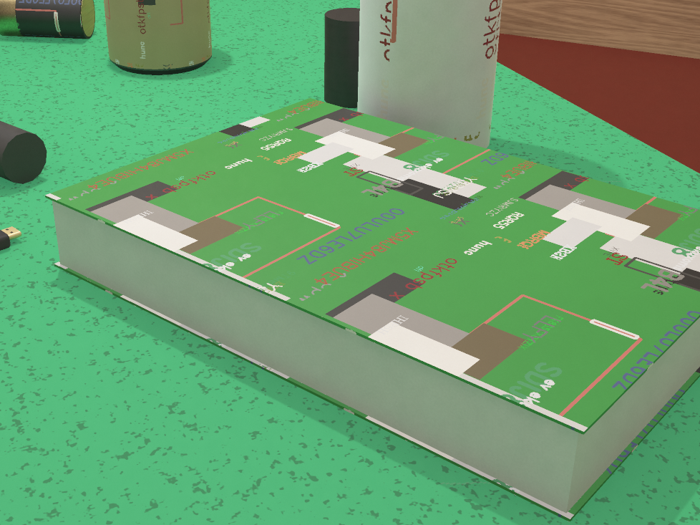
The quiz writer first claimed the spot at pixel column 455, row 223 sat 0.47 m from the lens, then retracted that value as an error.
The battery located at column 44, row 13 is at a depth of 0.685 m.
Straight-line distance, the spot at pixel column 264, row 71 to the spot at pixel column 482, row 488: 0.411 m.
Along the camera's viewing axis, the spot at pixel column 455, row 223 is 0.381 m out.
